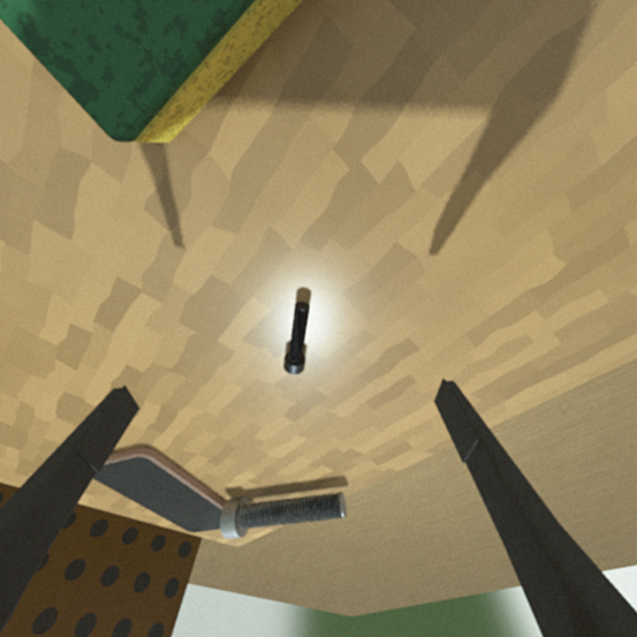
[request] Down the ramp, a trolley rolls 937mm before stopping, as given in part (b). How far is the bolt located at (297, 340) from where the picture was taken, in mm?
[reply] 135
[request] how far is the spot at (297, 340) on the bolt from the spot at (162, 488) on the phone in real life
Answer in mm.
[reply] 220
